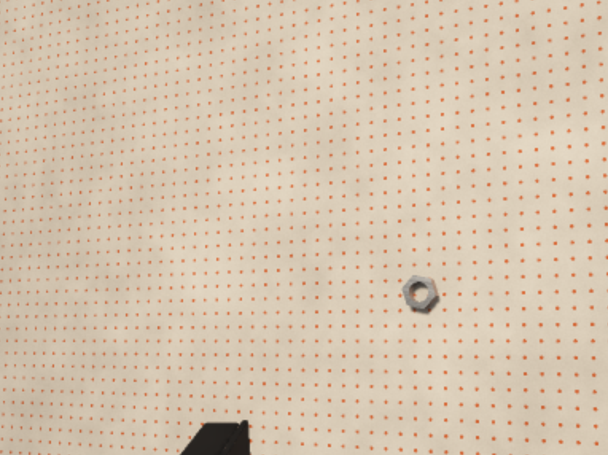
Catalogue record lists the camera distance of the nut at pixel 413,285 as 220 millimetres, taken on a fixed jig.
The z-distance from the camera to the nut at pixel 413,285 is 220 millimetres.
